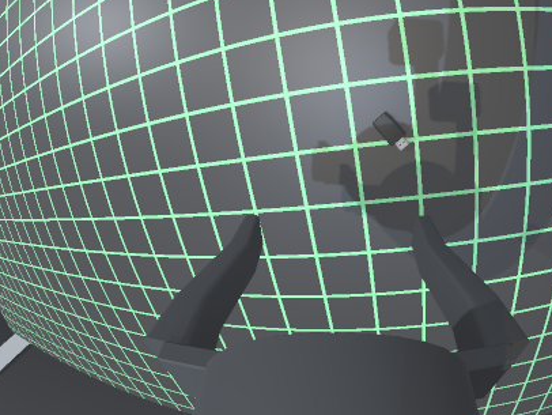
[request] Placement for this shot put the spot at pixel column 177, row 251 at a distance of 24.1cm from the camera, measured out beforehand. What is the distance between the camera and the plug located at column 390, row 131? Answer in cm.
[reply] About 15.4cm
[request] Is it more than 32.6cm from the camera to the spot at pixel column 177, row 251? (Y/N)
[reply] N
